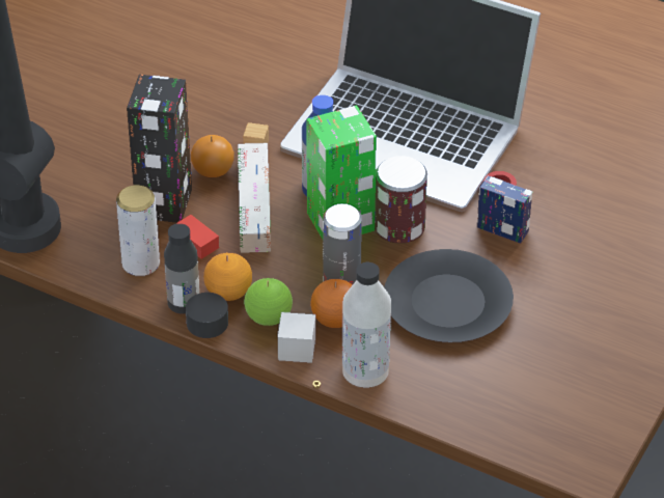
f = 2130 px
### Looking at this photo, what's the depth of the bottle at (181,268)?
2.9 metres

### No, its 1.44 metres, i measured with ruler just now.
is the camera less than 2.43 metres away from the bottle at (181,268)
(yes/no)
yes

